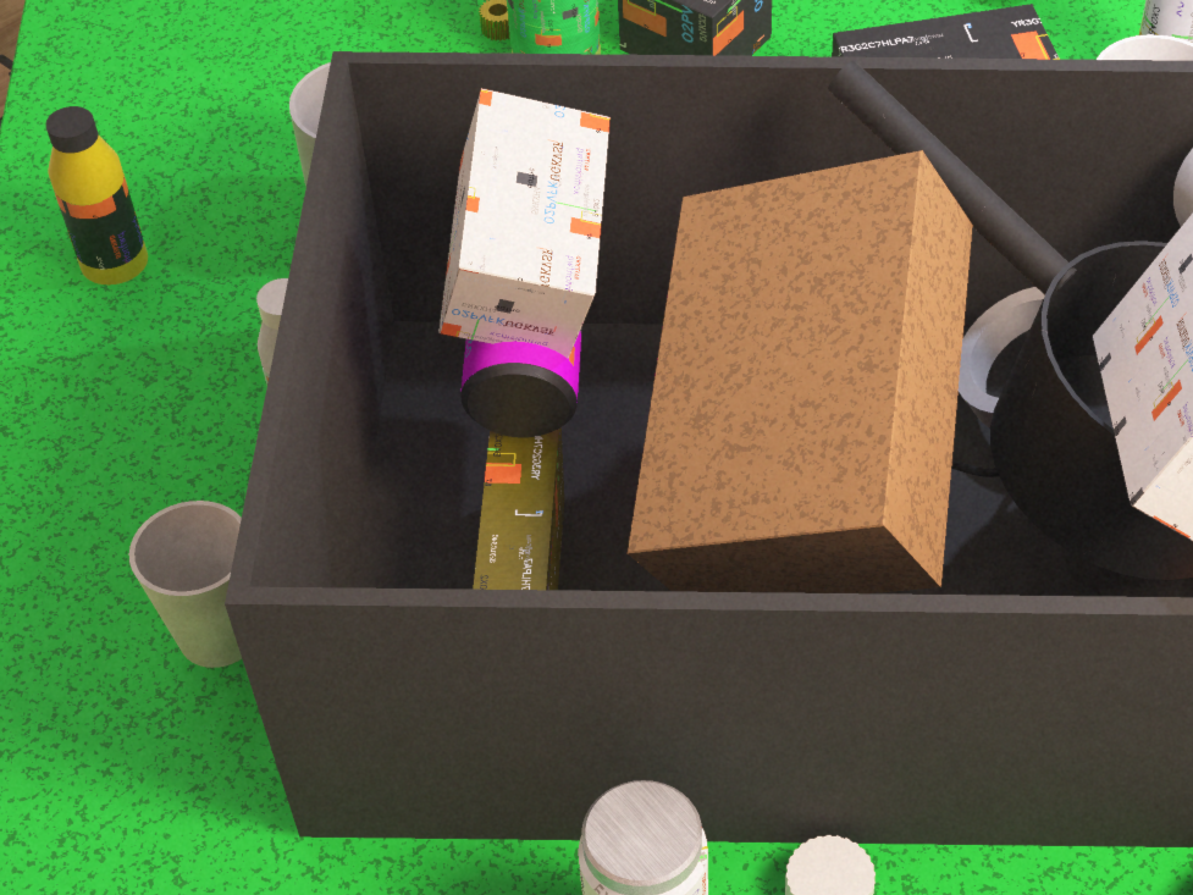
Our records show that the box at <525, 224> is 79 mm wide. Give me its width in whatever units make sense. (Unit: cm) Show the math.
Actual size = 7.9 cm (as stated)
There's nothing to calculate: the width is 7.9 cm.
